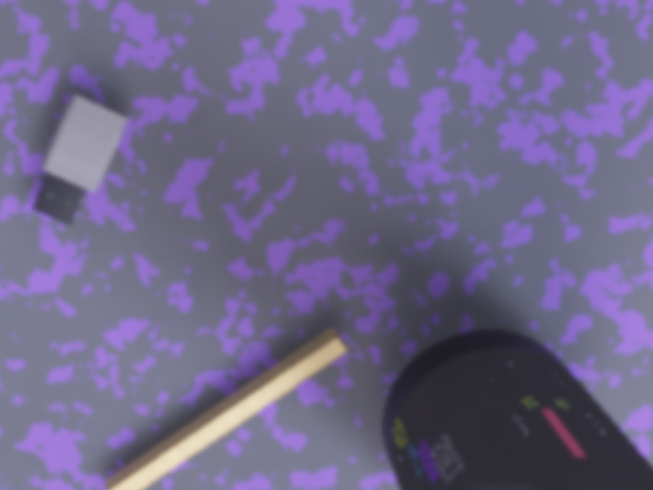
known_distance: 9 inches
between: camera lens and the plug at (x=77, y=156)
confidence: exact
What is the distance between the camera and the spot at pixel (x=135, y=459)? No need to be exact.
10 inches
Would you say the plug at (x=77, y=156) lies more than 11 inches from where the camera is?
no
